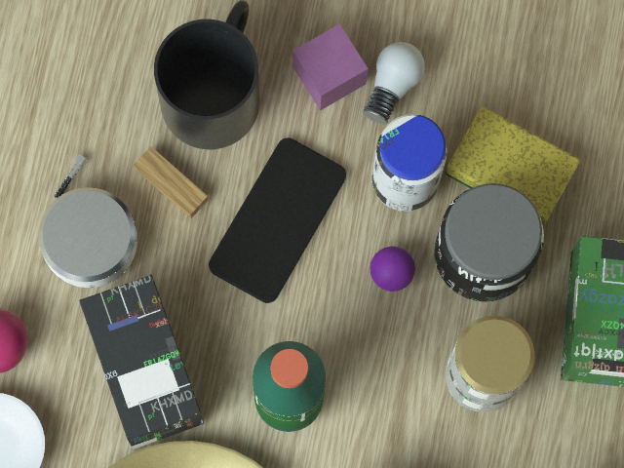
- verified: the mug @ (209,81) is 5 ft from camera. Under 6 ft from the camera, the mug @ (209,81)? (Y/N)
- Y.
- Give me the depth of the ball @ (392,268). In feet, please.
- 5 ft.
